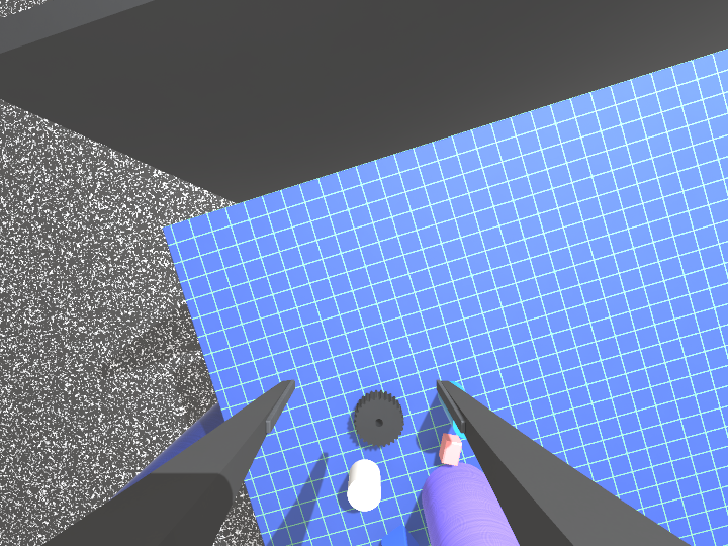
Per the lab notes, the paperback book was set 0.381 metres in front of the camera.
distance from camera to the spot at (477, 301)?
0.314 metres

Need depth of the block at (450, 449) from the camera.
0.304 metres

